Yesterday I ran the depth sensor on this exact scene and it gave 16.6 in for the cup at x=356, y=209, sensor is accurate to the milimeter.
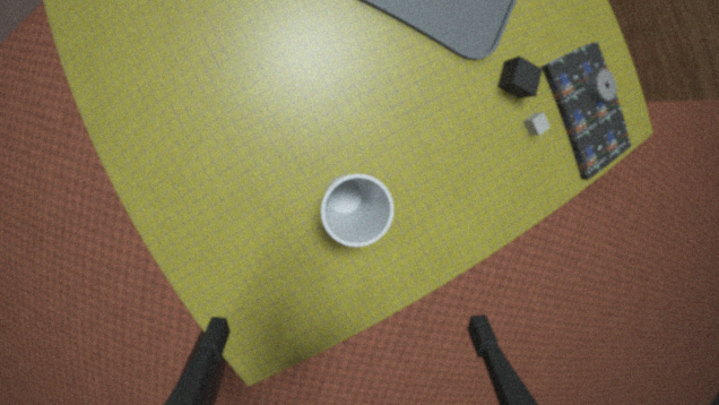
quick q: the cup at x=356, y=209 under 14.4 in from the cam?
no

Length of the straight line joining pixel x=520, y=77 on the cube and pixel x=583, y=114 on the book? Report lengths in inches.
Straight line: 5.7 in.

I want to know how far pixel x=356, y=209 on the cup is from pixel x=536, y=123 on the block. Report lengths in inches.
It comes to 10.4 in.

